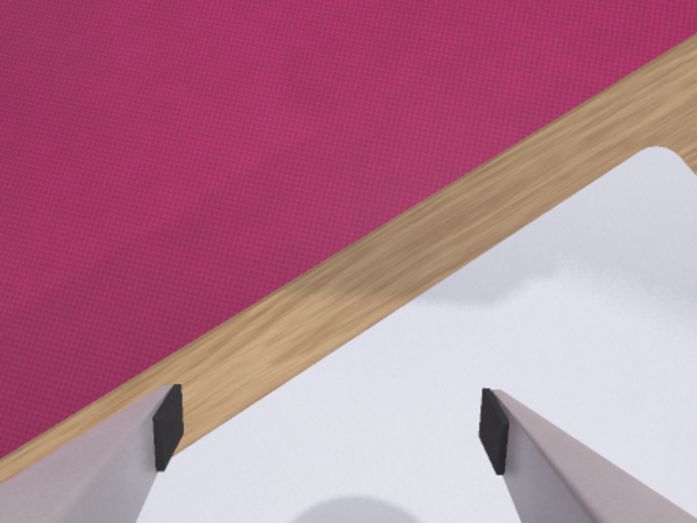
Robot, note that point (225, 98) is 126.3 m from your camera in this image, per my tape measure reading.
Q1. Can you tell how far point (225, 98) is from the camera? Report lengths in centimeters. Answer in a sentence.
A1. Roughly 126.3 cm. The 126.3 m figure must have the wrong number or unit.

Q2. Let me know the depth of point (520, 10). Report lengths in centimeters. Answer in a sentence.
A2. The depth is 125.5 cm.

